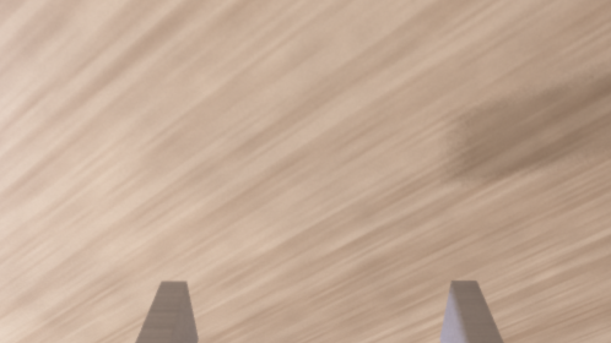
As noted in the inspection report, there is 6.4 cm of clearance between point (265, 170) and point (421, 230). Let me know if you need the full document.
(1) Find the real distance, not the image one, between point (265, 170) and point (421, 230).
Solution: 6.4 cm
